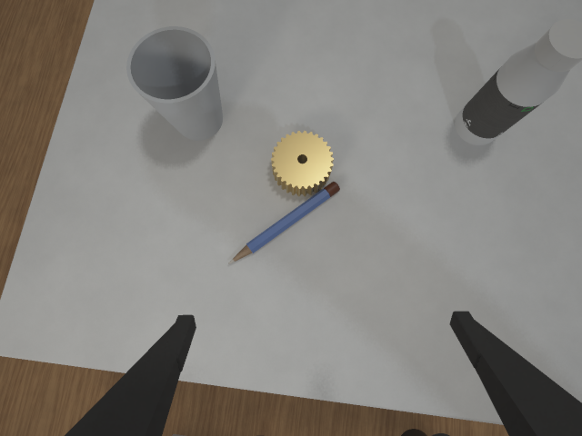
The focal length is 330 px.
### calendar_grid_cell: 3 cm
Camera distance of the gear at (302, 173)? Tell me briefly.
Estimated at 29 cm.

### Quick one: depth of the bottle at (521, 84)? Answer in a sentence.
The depth is 24.1 cm.

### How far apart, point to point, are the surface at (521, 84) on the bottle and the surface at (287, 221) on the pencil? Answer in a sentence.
I get 20.4 cm.

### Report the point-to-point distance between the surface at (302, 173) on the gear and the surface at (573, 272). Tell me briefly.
25.5 cm

